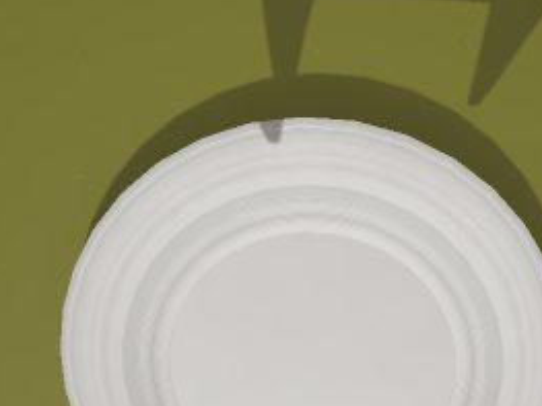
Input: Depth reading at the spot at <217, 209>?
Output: 27.4 cm
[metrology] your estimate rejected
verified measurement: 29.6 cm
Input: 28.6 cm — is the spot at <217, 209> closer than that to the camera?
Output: nope
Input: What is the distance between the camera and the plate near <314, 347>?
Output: 31.1 cm
